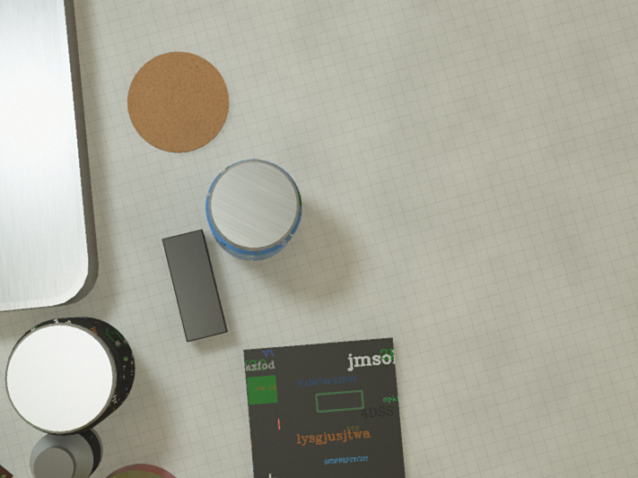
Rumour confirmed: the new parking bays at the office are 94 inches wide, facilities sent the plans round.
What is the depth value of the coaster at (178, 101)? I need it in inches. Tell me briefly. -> It's roughly 38 inches from the lens.
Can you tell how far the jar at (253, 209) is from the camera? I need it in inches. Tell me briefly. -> 33 inches.
